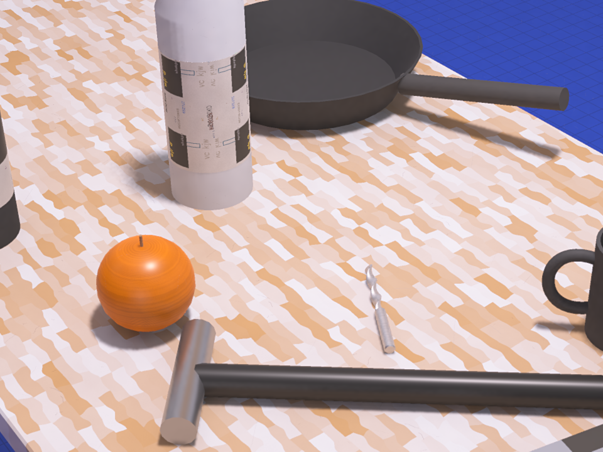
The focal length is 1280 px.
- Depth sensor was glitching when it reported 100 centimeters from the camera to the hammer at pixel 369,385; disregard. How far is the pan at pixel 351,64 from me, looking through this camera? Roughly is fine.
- 138 centimeters or so.
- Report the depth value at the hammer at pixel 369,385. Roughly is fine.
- 93 centimeters.
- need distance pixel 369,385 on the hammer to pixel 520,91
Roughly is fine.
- Approximately 39 centimeters.
